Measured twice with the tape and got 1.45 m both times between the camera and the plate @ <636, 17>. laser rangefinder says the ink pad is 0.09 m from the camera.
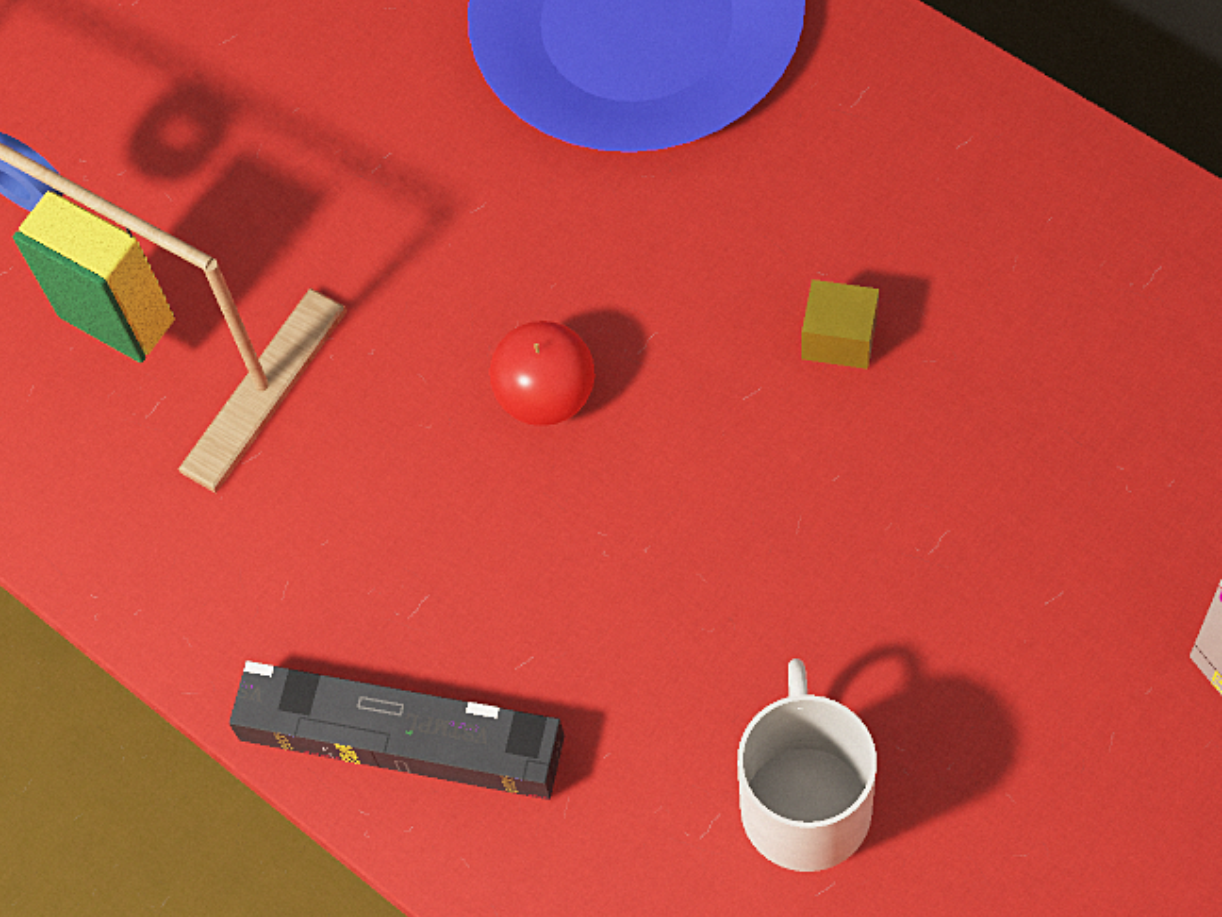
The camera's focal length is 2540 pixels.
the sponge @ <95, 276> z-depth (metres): 1.28
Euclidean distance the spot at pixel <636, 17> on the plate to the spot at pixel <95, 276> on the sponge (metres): 0.37
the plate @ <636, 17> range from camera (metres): 1.45
